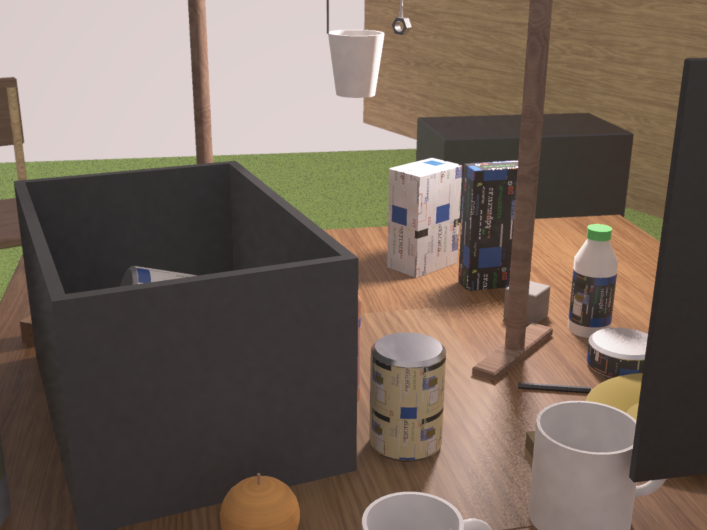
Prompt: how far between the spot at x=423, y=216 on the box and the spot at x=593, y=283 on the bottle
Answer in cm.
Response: 29.5

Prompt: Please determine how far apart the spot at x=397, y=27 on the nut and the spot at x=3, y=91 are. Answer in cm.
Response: 213.4

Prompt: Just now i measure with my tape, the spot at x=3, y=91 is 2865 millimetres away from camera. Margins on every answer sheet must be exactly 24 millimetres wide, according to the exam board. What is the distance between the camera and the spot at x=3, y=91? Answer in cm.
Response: 286.5

